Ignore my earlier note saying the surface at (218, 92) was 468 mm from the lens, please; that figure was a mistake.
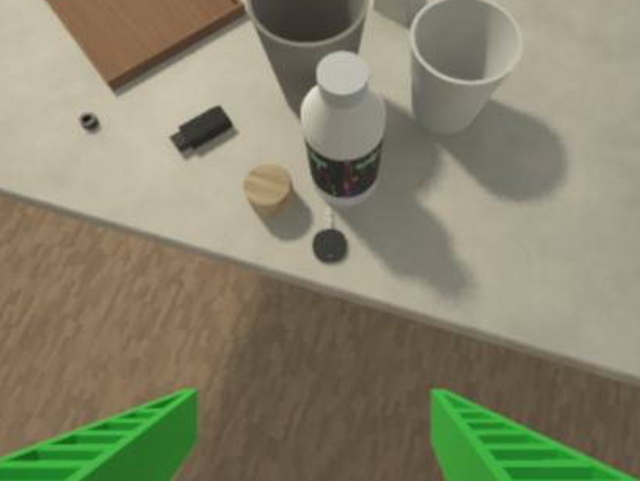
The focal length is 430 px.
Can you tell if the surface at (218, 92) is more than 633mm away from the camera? No.
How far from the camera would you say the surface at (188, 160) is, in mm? I'd say 379mm.
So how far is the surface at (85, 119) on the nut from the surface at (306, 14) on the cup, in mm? Around 212mm, point to point.
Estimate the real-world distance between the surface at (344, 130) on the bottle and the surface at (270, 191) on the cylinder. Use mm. Straight line: 91mm.
